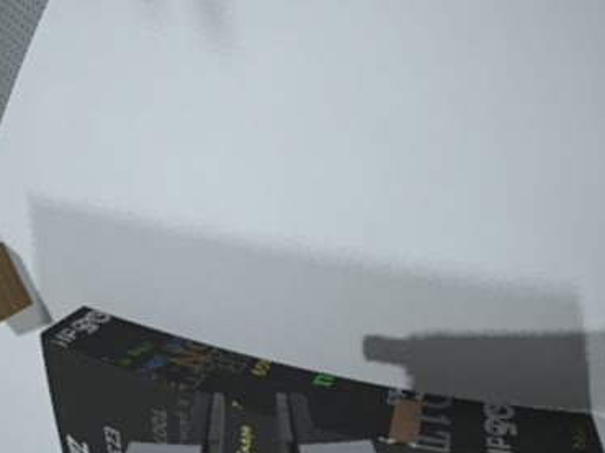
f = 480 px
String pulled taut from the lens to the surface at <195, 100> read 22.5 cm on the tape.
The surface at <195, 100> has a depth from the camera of 22.5 cm.
